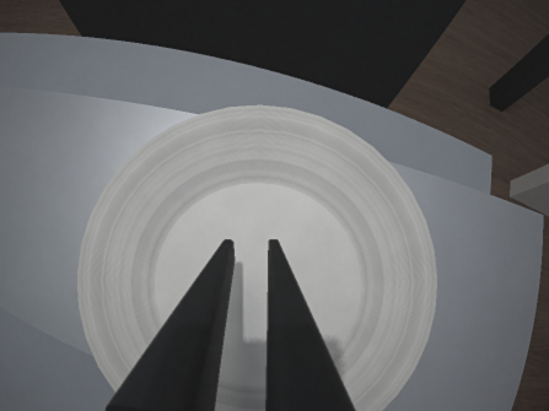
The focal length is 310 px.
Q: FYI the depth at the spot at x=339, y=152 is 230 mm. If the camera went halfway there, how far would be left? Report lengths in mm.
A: 115
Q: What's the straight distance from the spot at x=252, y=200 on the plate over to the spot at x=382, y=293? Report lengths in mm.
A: 120
